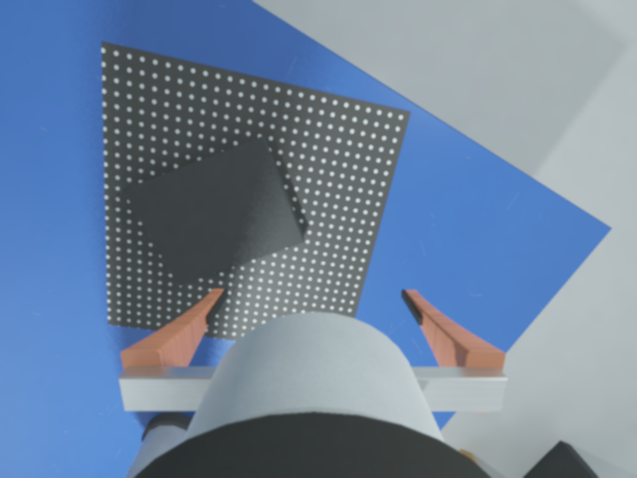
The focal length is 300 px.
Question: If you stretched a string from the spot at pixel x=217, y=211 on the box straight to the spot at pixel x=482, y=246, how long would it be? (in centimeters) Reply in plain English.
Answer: Roughly 36.7cm in a straight line.

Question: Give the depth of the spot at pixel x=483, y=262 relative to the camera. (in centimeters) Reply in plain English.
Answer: The camera is 44.2cm from the spot at pixel x=483, y=262.

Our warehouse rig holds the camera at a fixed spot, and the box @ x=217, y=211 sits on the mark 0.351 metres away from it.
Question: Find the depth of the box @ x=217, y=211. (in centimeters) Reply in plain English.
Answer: 35.1cm, as you mentioned.

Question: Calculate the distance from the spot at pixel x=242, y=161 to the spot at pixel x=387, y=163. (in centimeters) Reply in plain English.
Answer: Straight line: 17.1cm.

